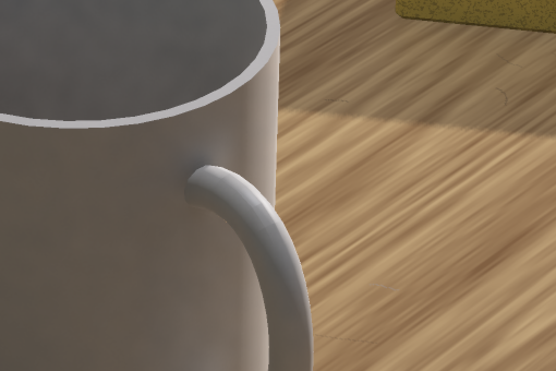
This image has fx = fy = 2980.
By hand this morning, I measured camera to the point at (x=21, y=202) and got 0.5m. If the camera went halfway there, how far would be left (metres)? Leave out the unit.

0.25

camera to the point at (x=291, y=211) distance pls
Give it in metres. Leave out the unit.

0.623

